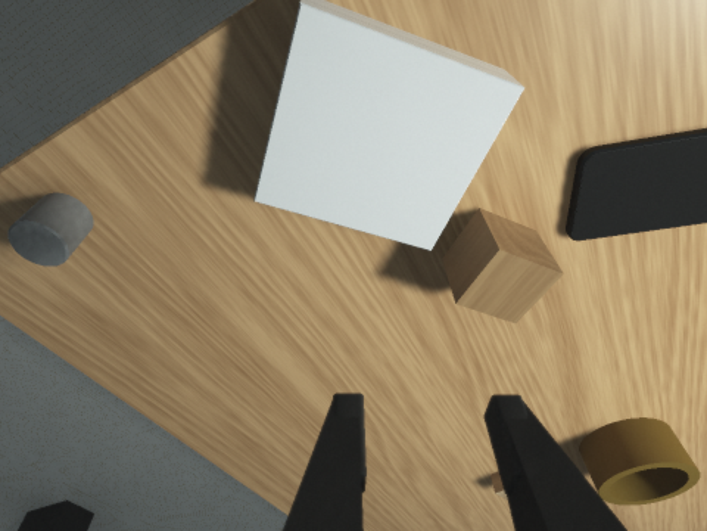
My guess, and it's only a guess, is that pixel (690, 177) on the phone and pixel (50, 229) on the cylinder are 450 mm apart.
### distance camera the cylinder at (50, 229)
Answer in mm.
255 mm.

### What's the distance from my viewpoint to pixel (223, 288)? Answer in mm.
336 mm.

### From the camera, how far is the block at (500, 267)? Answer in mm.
267 mm.

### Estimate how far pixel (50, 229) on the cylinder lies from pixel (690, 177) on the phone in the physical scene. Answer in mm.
399 mm.

